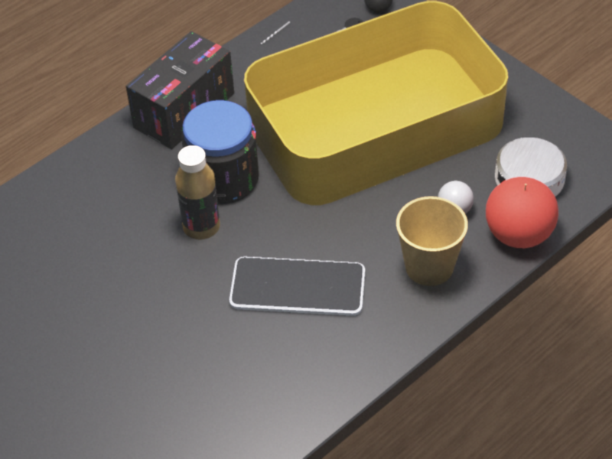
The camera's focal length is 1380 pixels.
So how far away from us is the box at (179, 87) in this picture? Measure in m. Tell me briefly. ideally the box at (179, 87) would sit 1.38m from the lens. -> The range from the camera to the box at (179, 87) is 1.72m.
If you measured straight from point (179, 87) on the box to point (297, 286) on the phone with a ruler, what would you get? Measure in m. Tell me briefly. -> Going straight from point (179, 87) on the box to point (297, 286) on the phone covers 0.31m.
